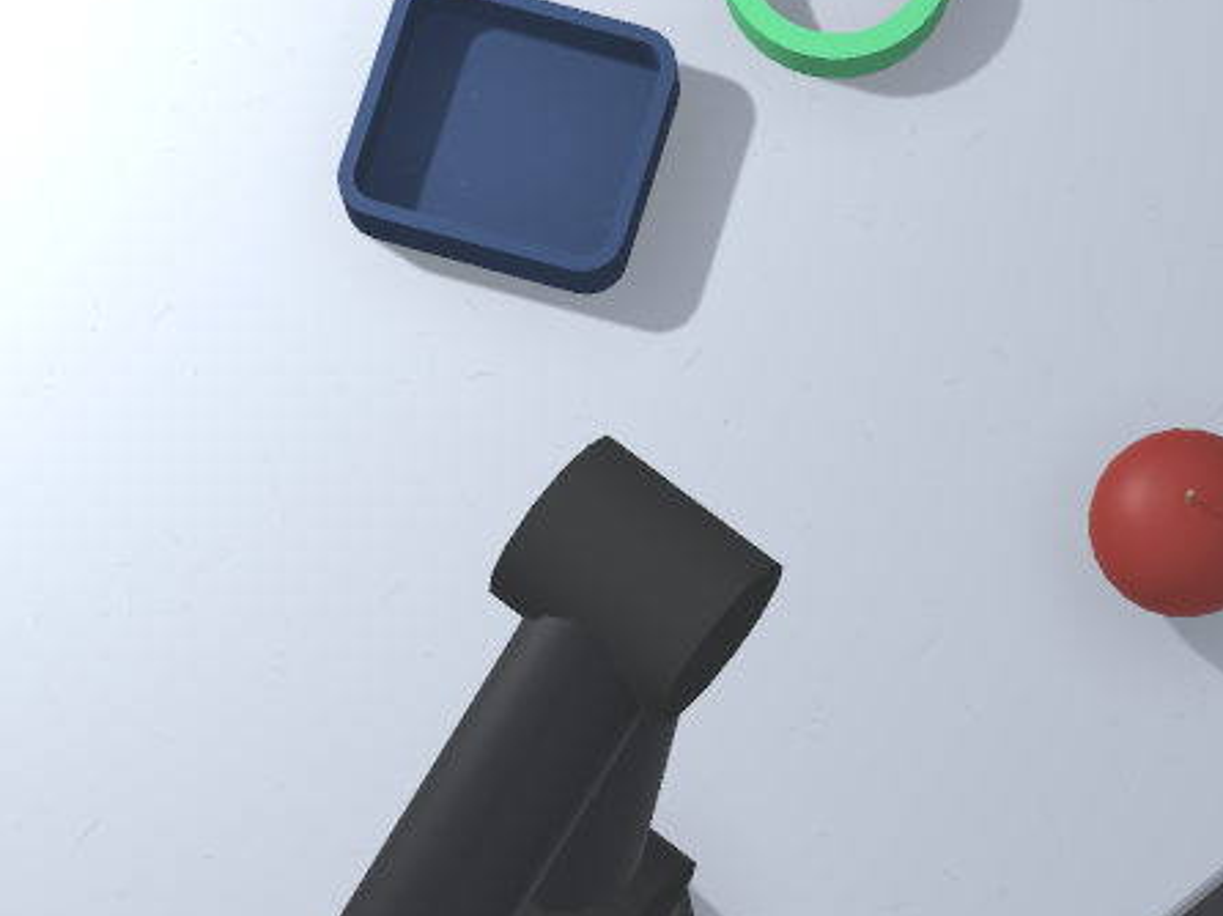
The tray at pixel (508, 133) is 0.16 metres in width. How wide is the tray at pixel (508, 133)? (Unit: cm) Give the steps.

Actual span ≈ 16.0 cm (your figure)
So the width is 16.0 cm.
